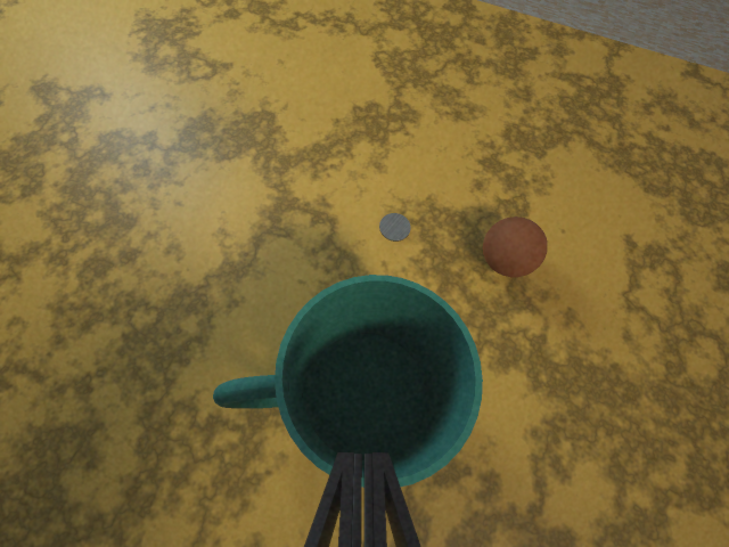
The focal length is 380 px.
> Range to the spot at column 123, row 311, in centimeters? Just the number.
26.8
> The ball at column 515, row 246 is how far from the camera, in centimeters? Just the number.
25.9
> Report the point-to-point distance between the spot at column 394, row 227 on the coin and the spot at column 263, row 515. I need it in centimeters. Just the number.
21.4
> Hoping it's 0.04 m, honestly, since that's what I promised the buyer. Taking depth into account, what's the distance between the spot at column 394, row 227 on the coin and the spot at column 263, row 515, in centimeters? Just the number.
21.4
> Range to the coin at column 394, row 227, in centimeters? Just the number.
30.4
